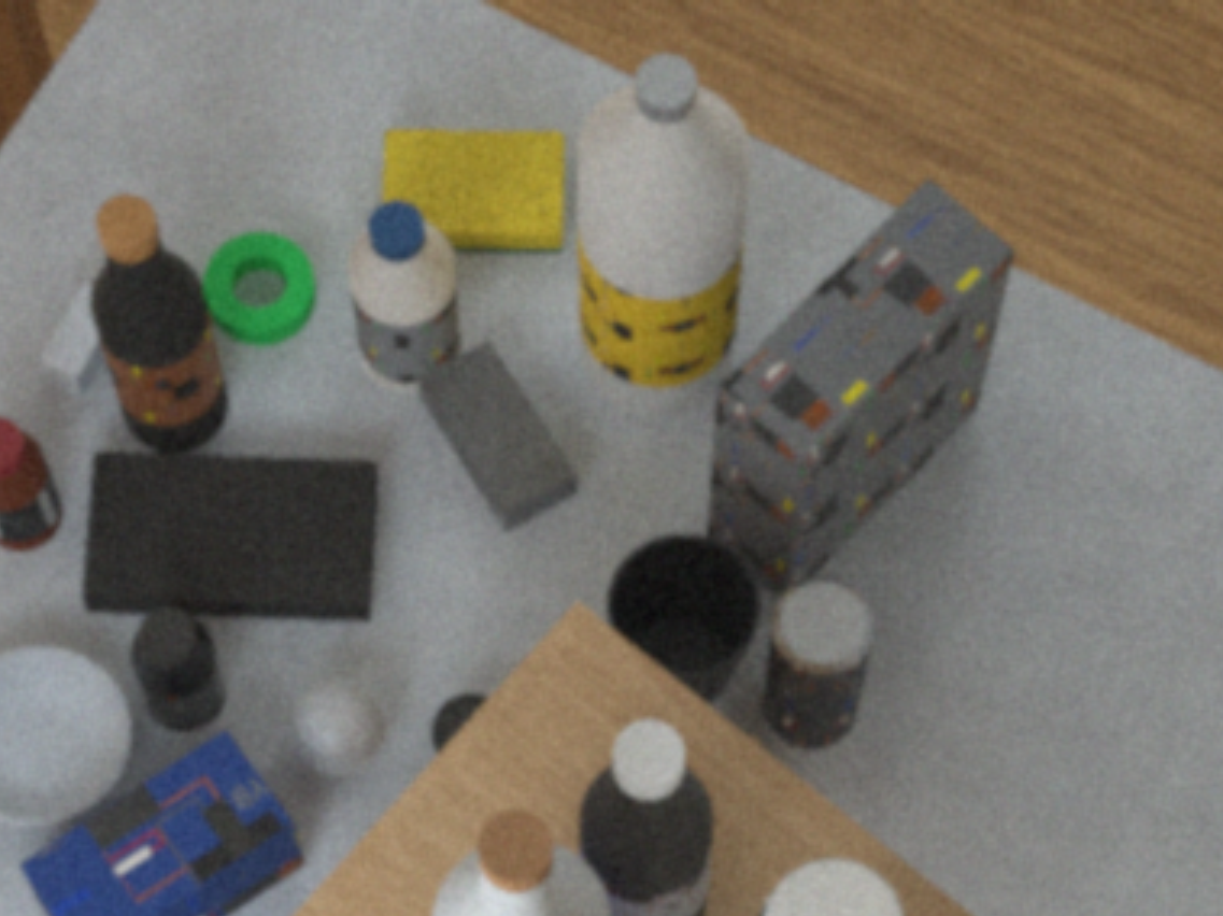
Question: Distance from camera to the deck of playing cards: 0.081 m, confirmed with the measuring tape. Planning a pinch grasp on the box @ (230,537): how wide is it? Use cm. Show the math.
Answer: Depth ≈ 206.8 cm
Edges: (227, 614), (232, 456)
Span in pixels = sqrt((232 - 227)^2 + (614 - 456)^2) = 158 px
Focal length ≈ 3780 px
Actual span = depth * span in pixels / focal length = 206.8 * 158 / 3780 = 8.6 cm
